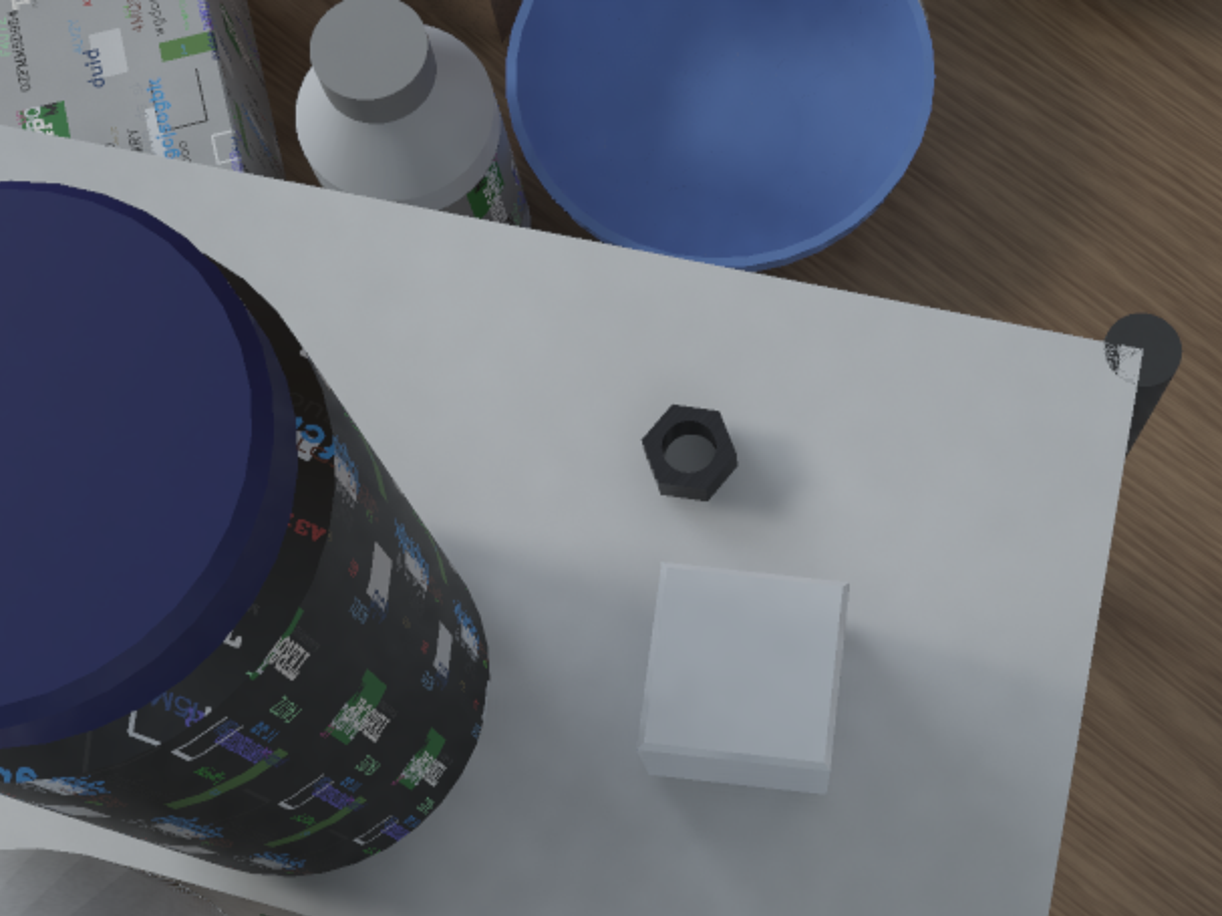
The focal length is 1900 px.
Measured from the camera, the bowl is 0.597 metres away.
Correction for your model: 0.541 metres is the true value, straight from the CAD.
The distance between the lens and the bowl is 0.541 metres.
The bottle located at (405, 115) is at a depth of 0.446 metres.
